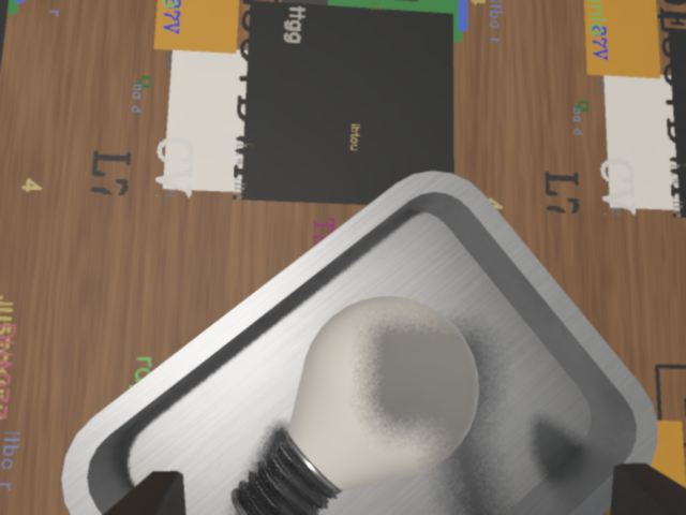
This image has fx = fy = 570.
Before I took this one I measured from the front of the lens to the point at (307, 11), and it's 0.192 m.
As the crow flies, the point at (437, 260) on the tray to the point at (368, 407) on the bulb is 0.067 m.
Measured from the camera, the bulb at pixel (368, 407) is 0.129 m away.
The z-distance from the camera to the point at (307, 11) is 0.192 m.
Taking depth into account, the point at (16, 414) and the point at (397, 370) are 0.117 m apart.
